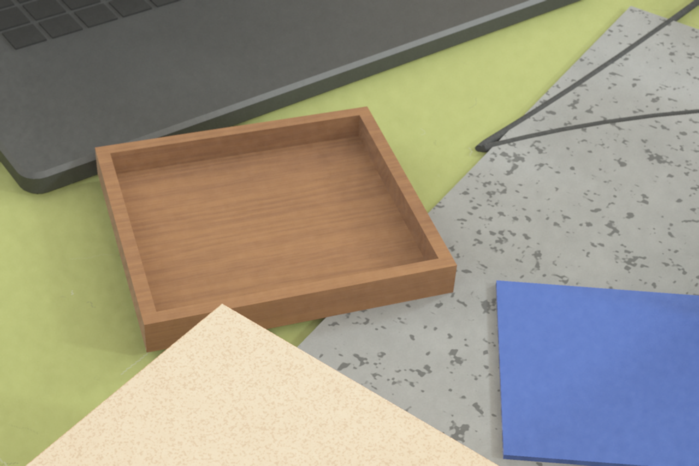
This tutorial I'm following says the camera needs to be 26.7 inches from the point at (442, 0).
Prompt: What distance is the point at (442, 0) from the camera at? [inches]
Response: In camera coordinates, the point at (442, 0) has a depth of 25.4 inches.

